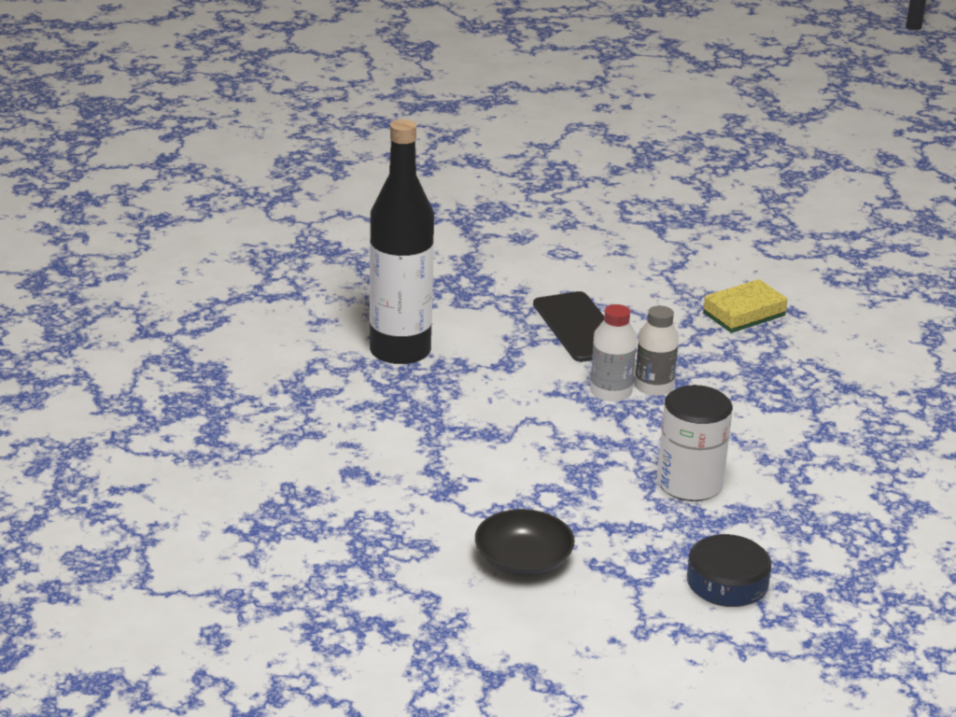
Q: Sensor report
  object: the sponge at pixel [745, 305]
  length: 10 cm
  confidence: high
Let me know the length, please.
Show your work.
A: Real size = 10.0 cm (from the question)
No estimate is needed, so the answer is 10.0 cm.
